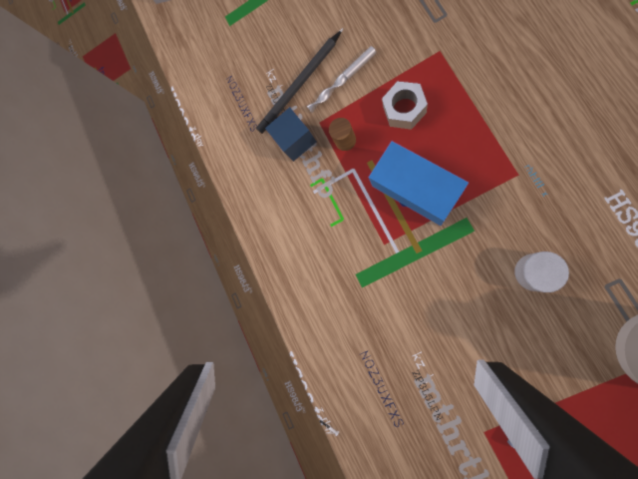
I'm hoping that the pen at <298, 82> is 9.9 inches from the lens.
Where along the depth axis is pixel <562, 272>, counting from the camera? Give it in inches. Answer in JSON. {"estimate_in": 12.6}
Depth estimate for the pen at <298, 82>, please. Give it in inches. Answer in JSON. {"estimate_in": 16.4}
